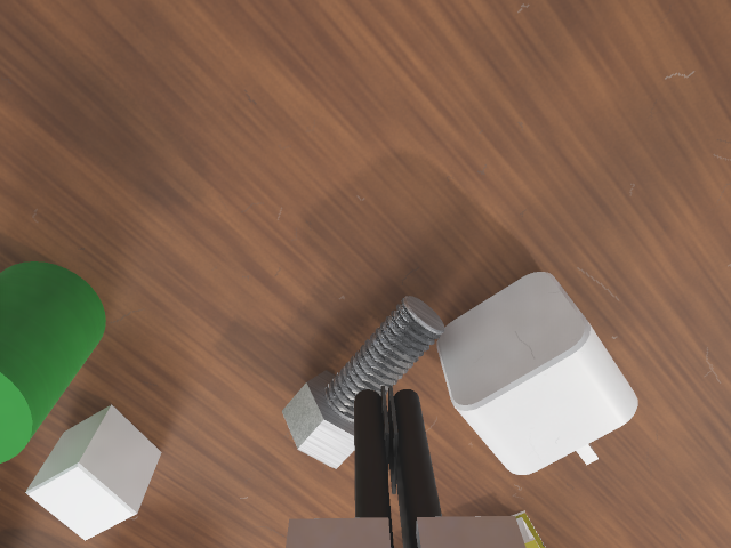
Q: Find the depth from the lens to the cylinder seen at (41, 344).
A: It's roughly 145 millimeters from the lens.
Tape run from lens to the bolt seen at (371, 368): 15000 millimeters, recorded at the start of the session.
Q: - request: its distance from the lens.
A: Roughly 169 millimeters. The 15000 millimeters figure must have the wrong number or unit.
